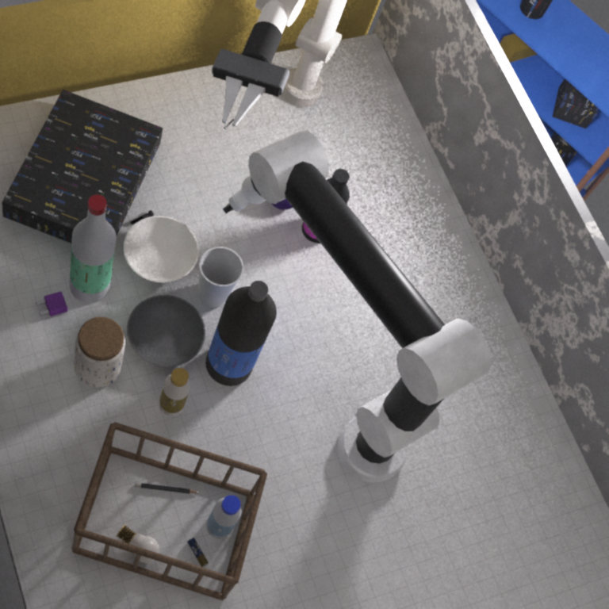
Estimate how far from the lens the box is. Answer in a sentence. Along the camera's viewing axis, the box is 2.13 meters out.
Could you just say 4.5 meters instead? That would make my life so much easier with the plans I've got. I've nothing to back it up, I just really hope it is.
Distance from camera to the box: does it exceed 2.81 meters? No
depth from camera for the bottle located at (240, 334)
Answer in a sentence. The camera depth at the bottle located at (240, 334) is 1.84 meters.
